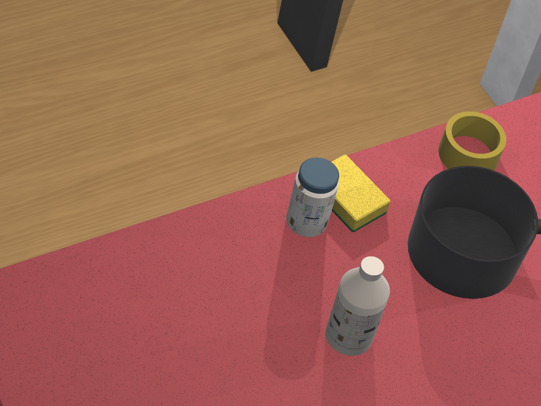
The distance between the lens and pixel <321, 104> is 3.45 m.
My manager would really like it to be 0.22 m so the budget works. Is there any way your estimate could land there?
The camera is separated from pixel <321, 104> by 3.45 m.
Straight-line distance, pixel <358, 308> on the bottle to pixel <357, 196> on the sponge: 0.27 m.
